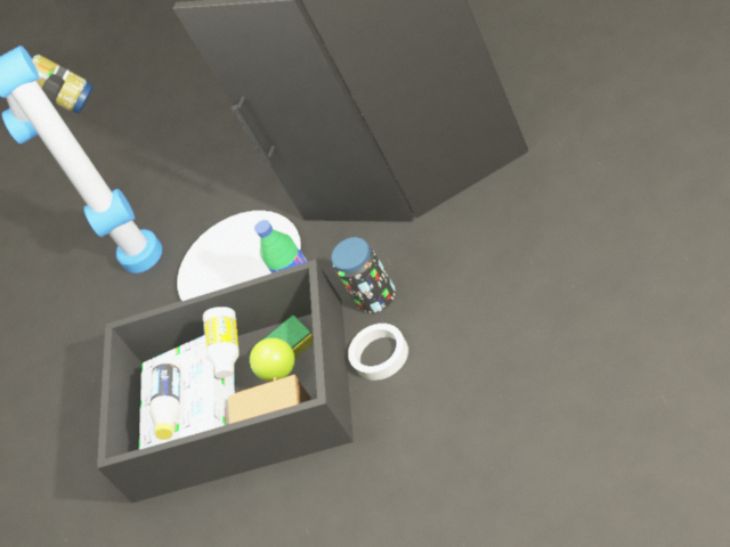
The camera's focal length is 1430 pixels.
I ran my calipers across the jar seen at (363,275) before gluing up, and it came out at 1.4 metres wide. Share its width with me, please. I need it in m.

1.4 metres can't be right. It looks like about 0.07 metres.

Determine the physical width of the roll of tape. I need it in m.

0.09 metres

